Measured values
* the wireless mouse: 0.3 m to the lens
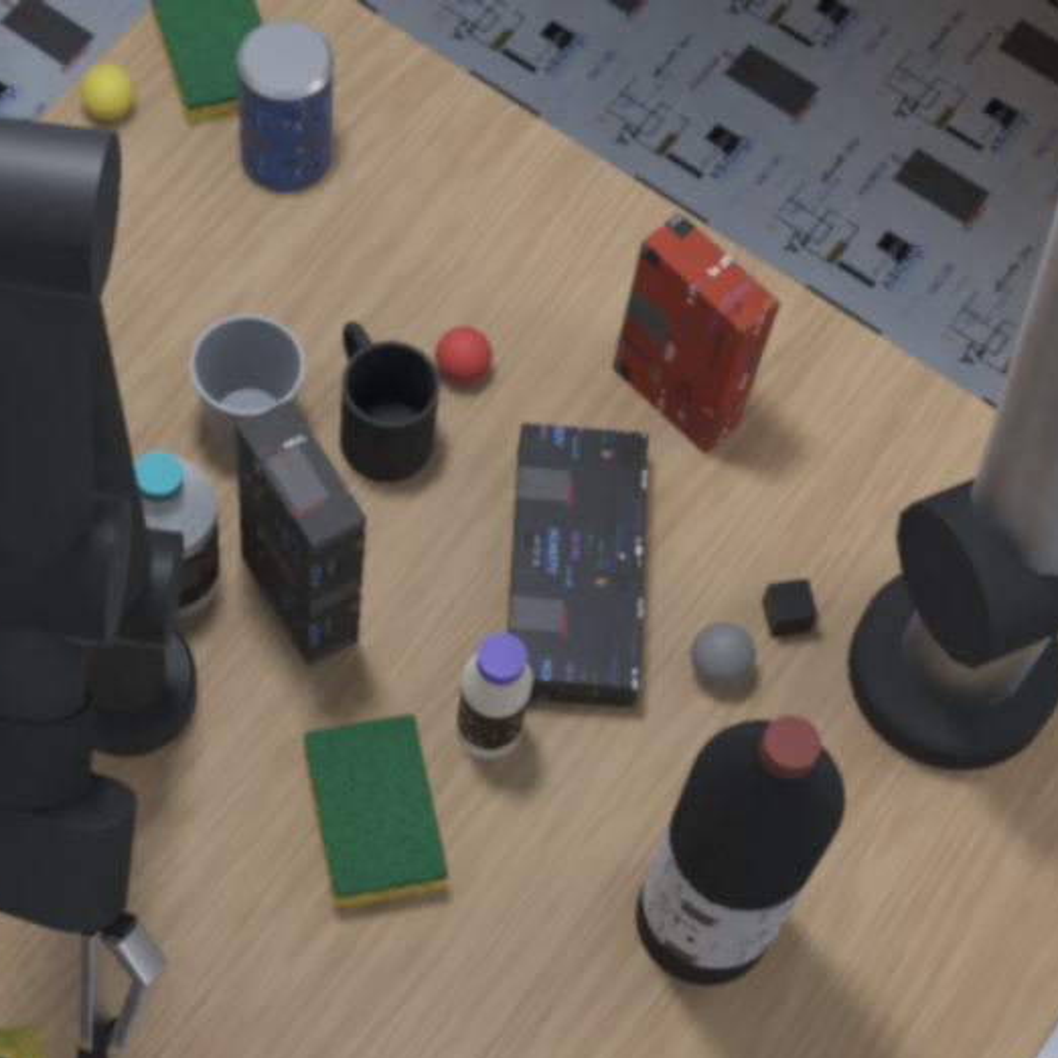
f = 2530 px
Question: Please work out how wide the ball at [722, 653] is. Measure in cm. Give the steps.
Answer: Distance from the camera ≈ 165.3 cm
Edge pixels: (692, 654), (754, 654)
Size in pixels = 754 - 692 = 62 px
Physical size = distance from the camera * size in pixels / focal length = 165.3 * 62 / 2530 = 4.1 cm
